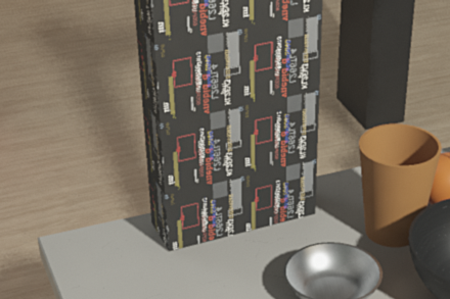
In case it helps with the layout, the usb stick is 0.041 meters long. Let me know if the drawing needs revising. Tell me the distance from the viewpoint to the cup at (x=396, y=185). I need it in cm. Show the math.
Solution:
Physical size ~ 13.6 cm
Opposite edges: (398, 123), (407, 245)
Apparent size = sqrt((407 - 398)**2 + (245 - 123)**2) = 122 px
Focal length ~ 1060 px
Distance from the camera = focal length * physical size / apparent size = 1060 * 13.6 / 122 = 118.2 cm
